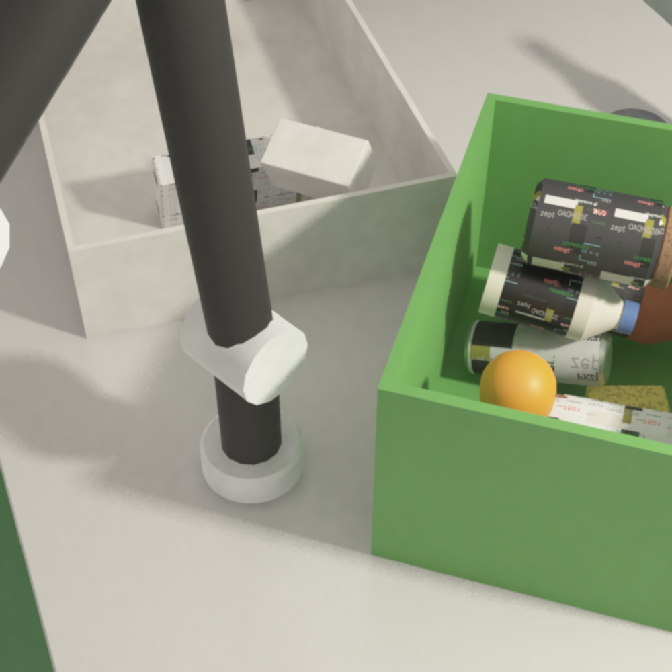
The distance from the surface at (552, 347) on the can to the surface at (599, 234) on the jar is 14.5cm.
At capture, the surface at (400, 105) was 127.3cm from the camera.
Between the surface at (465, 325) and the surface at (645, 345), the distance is 17.6cm.
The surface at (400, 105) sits 127.3cm from the camera.
